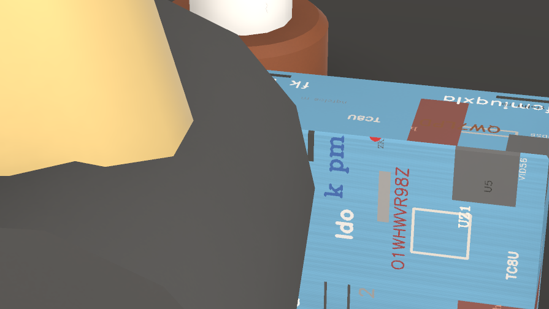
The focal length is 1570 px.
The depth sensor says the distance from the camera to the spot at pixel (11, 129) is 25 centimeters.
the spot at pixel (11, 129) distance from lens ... 25 centimeters.
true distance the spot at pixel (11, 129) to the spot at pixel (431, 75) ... 35 centimeters.
